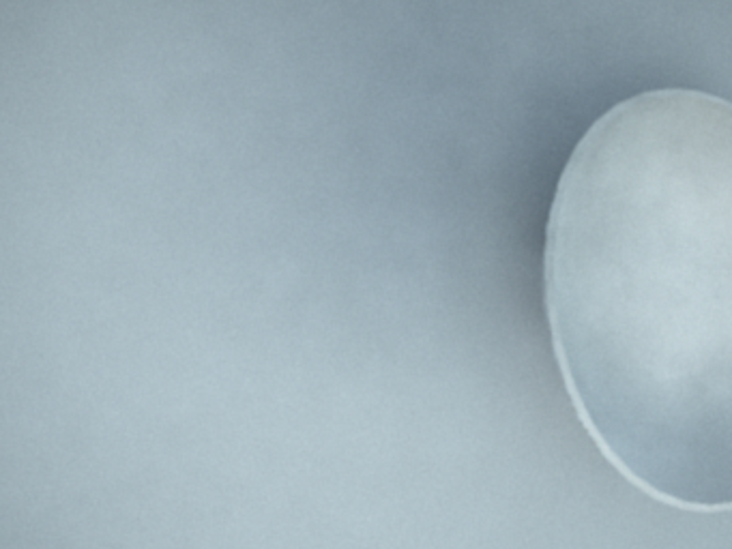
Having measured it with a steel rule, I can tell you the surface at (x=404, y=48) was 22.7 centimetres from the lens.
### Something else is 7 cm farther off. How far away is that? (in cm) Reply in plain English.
That would be 29.7 cm.

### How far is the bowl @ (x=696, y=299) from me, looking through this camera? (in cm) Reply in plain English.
21.5 cm.

